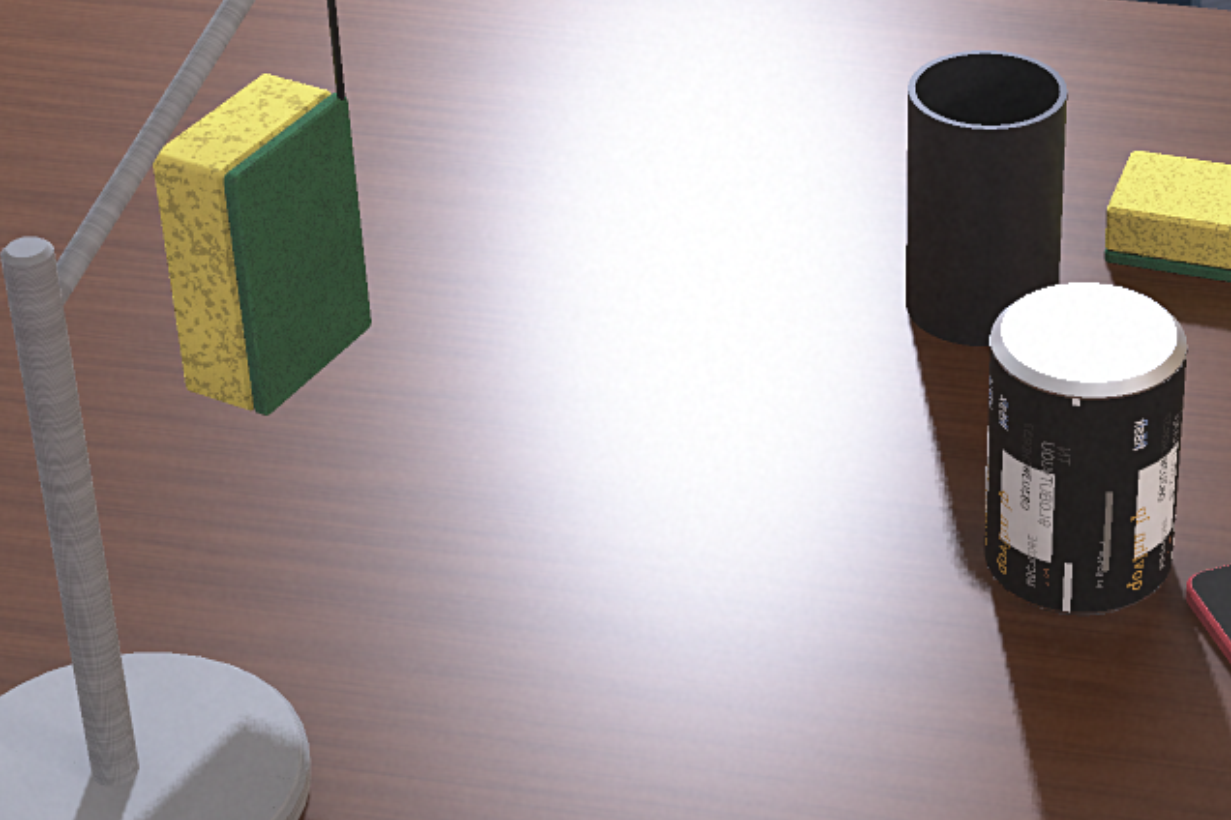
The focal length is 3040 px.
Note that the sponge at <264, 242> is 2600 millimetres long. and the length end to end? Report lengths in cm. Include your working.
2600 millimetres can't be right, so I'll go by the picture.
Depth ≈ 109.9 cm
Edges: (245, 88), (279, 405)
Apparent size = √((279 - 245)² + (405 - 88)²) = 319 px
Physical size = depth · apparent size / focal length = 109.9 · 319 / 3040 = 11.5 cm
